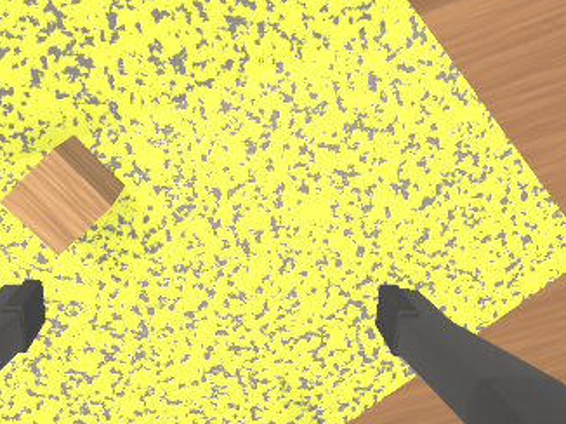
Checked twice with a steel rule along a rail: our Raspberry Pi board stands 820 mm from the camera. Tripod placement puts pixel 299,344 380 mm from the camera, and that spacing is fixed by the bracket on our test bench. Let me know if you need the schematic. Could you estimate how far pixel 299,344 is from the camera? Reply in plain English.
The depth is 380 mm.
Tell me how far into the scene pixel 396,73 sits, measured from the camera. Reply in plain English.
327 mm.
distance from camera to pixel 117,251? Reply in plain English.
The camera is 340 mm from pixel 117,251.
